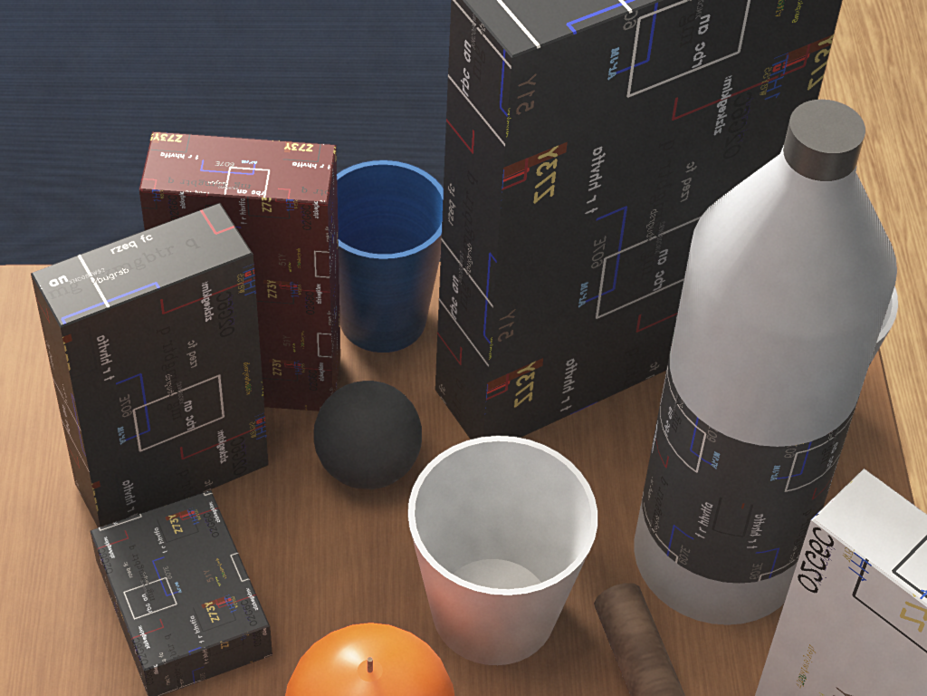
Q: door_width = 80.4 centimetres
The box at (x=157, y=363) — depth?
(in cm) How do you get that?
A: Actual span ≈ 10.0 cm
Endpoints: (54, 387), (259, 344)
Span in the image = √((259 − 54)² + (387 − 344)²) = 209 px
Focal length ≈ 1940 px
Depth = focal length × actual span ÷ span in the image = 1940 × 10.0 ÷ 209 = 92.8 cm
